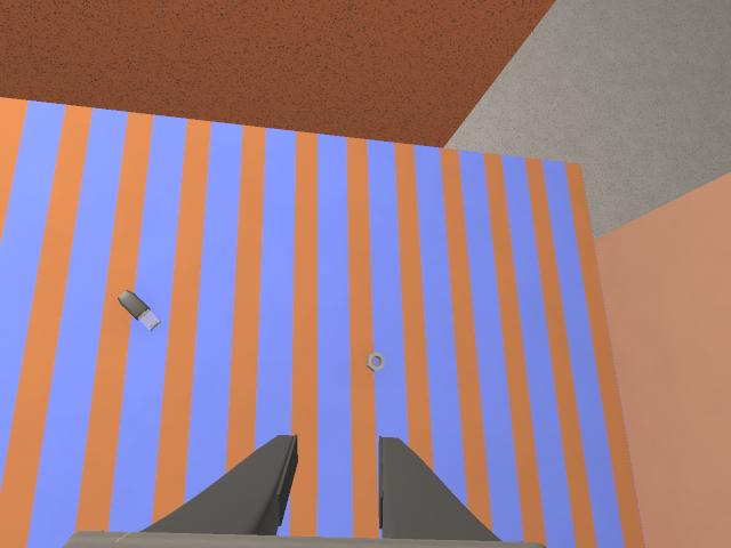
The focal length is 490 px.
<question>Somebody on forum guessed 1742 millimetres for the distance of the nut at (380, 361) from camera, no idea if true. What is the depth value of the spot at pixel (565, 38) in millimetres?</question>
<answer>1675 millimetres</answer>
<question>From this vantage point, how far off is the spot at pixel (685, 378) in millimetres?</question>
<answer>713 millimetres</answer>
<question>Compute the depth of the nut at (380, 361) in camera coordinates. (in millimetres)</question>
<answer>466 millimetres</answer>
